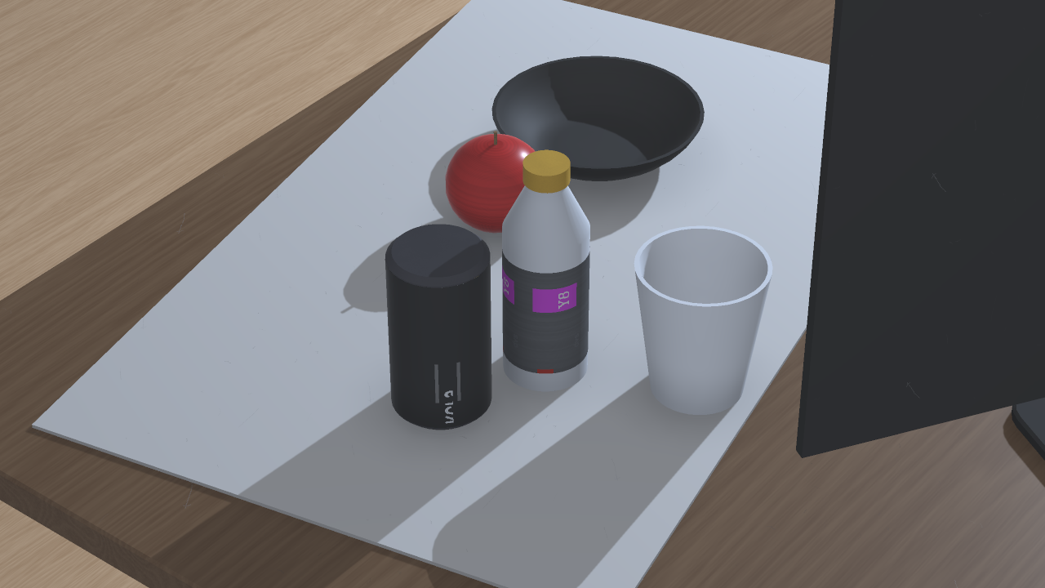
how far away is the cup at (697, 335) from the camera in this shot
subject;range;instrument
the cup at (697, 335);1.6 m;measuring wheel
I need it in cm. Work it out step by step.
Distance ≈ 160.0 cm (your figure)
So the depth is 160.0 cm.
